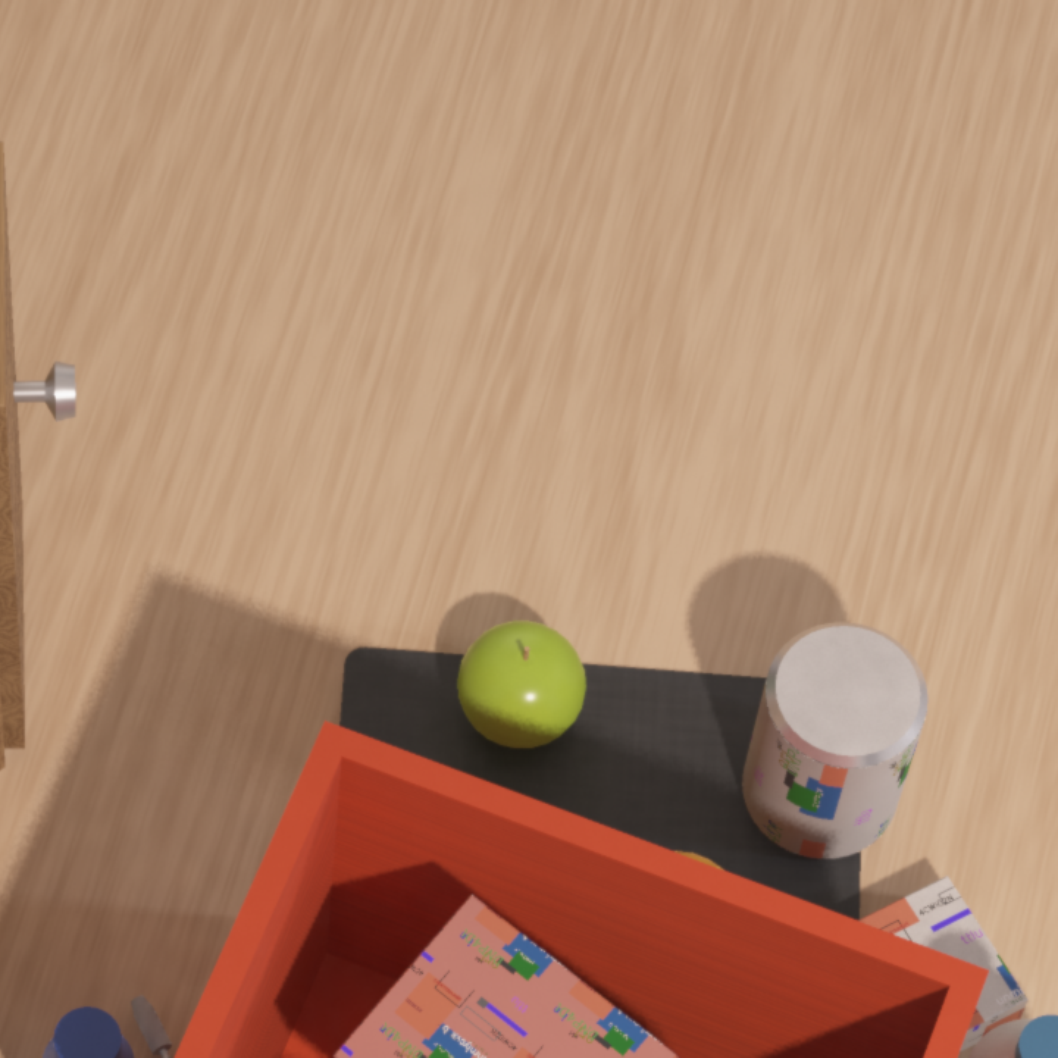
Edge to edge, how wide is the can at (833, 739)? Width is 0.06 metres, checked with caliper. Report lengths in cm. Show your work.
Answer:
Actual span = 6.0 cm (from the question)
There's nothing to calculate: the width is 6.0 cm.
